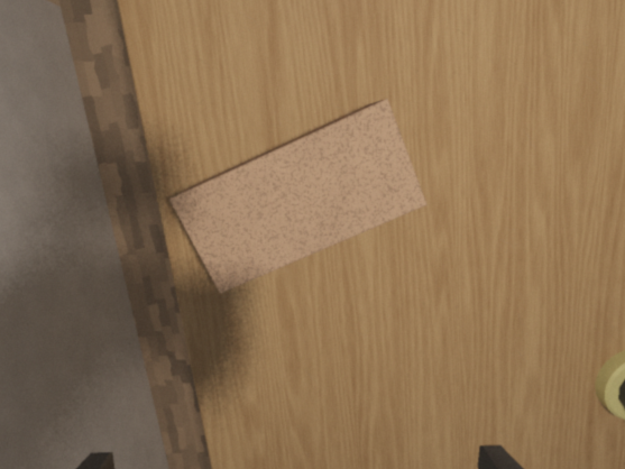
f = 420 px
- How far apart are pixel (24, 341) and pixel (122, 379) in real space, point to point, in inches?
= 15.3
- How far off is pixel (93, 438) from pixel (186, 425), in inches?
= 15.6
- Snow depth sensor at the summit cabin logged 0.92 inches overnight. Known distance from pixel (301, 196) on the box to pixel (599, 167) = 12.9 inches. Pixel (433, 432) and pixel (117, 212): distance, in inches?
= 36.3
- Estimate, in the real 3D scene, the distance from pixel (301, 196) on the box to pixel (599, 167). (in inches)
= 12.9
